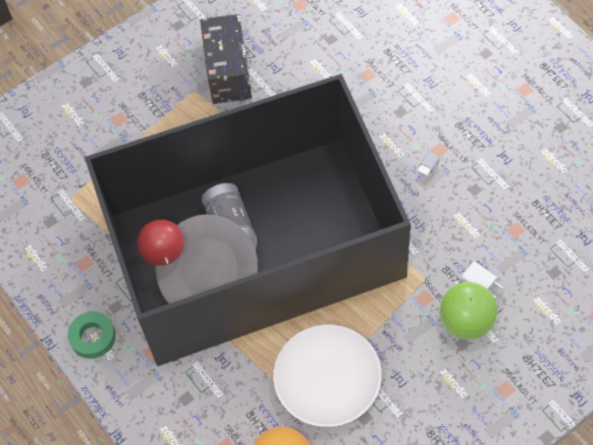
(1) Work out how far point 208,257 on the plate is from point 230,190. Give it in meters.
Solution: 0.11
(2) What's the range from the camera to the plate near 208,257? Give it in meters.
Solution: 1.79
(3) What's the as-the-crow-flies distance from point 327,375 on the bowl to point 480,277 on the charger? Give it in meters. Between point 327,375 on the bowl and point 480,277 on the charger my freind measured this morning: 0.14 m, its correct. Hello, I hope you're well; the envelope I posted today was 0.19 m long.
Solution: 0.14
